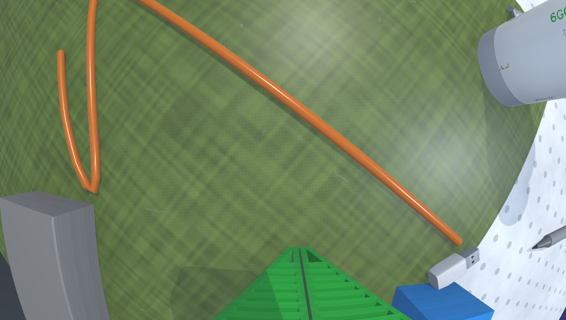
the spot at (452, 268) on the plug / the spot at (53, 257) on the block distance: 19 cm.
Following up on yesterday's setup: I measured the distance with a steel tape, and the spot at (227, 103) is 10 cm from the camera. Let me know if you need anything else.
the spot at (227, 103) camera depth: 10 cm.
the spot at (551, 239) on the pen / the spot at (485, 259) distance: 7.1 cm.
